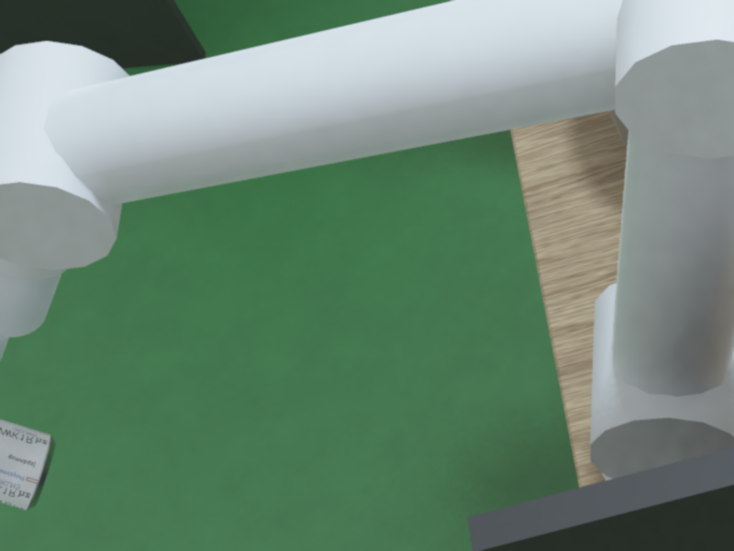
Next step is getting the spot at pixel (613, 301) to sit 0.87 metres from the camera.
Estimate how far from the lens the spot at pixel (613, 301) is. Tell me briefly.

It's 1.4 metres away.

